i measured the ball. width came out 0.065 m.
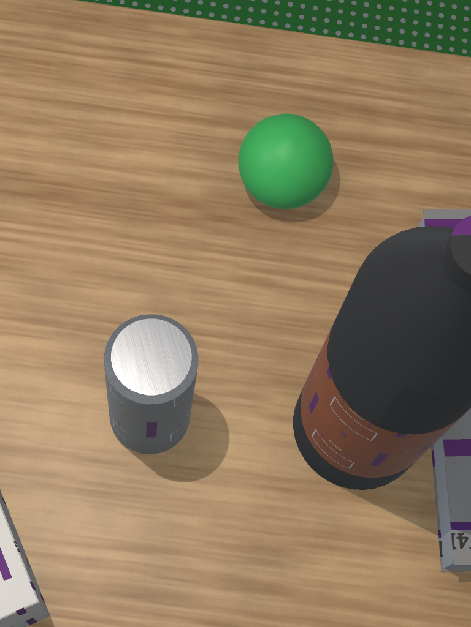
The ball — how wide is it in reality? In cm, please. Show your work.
Real span ≈ 6.5 cm (as stated)
No estimate is needed, so the answer is 6.5 cm.
